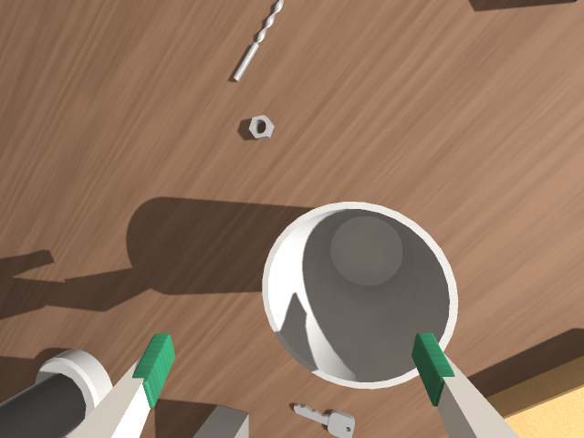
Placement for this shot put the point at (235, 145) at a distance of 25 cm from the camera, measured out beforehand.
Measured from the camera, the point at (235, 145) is 25 cm away.
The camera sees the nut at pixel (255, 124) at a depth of 23.8 cm.
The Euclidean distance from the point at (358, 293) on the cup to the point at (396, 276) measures 2.9 cm.
